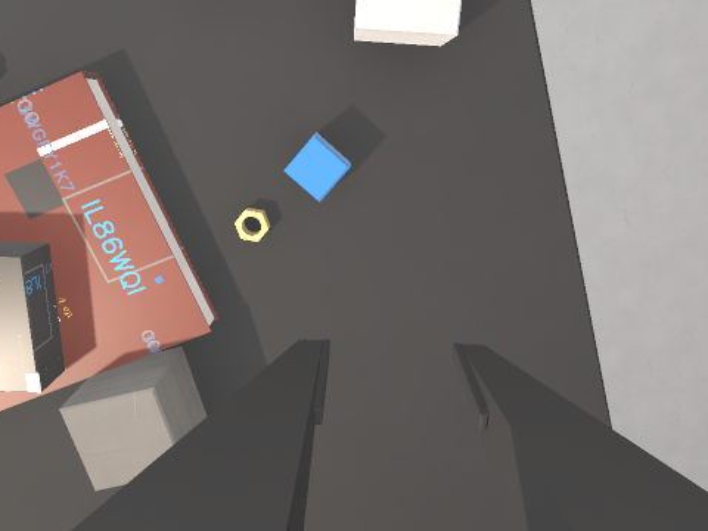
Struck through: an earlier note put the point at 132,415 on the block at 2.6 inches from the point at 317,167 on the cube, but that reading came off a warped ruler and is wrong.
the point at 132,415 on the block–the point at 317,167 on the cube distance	6.2 inches
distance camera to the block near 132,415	10.7 inches
